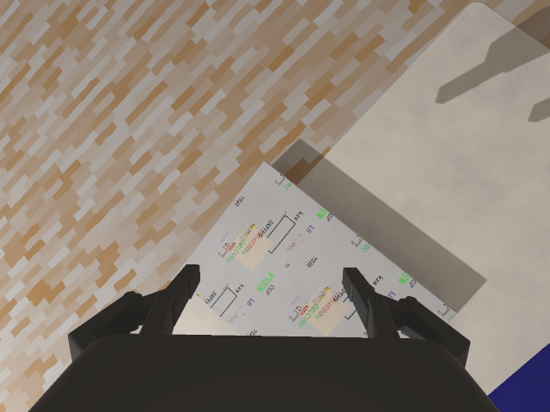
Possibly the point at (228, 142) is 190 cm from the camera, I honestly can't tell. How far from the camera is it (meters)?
0.322
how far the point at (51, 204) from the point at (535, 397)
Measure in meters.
1.595
